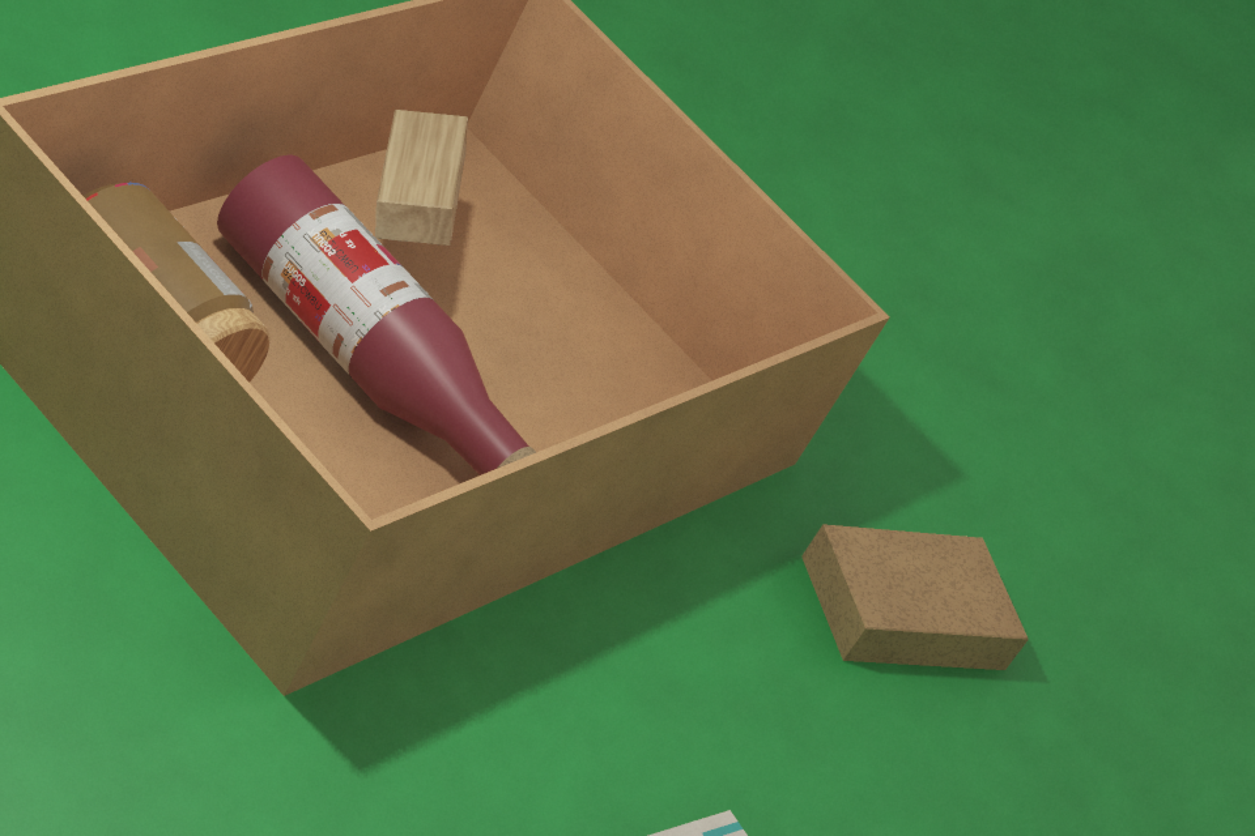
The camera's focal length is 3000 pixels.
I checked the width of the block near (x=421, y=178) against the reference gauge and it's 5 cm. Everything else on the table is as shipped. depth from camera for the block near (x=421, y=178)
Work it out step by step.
True size = 5.0 cm (as stated)
Endpoints: (382, 171), (459, 183)
Size in pixels = √((459 − 382)² + (183 − 171)²) = 78 px
Distance = focal length × true size / size in pixels = 3000 × 5.0 / 78 = 192.3 cm
